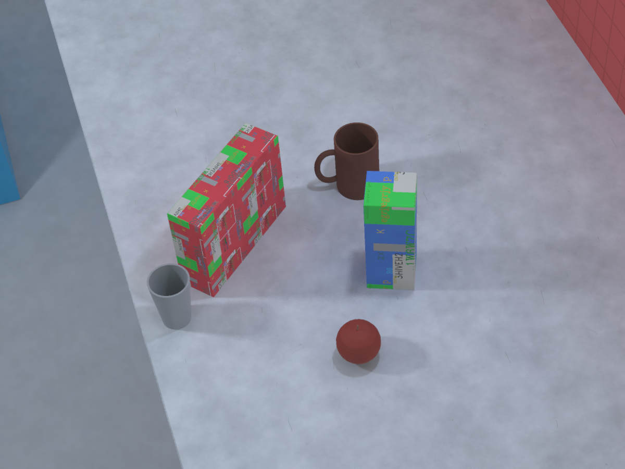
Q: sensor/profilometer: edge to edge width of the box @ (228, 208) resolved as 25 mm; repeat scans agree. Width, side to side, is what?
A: I think there's been a mix-up: it looks like 25 cm, not 25 mm.
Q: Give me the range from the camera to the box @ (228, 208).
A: 200 cm
